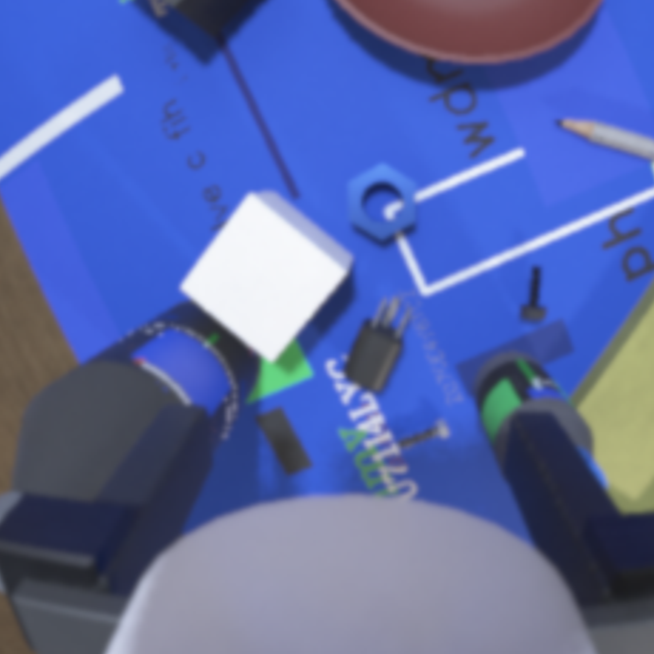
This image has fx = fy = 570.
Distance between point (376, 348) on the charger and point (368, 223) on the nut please around 60 mm
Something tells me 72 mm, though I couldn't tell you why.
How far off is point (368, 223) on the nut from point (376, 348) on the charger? around 60 mm
